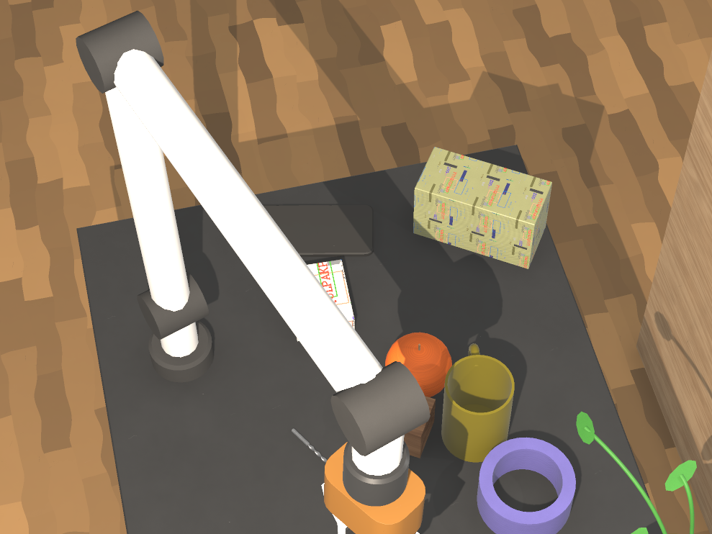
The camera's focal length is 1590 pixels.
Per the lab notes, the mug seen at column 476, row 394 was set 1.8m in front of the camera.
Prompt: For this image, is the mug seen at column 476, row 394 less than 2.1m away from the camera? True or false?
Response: True

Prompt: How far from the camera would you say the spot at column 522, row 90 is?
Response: 2.9m

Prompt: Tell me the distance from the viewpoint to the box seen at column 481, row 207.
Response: 1.9m

